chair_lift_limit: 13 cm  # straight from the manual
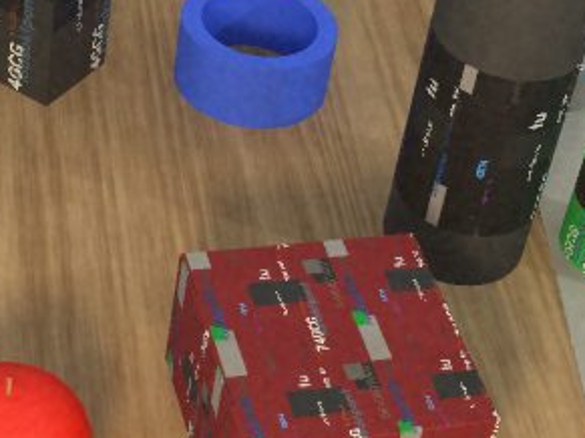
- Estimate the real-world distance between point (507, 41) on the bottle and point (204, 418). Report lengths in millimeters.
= 253
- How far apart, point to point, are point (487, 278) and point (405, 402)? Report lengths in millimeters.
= 204
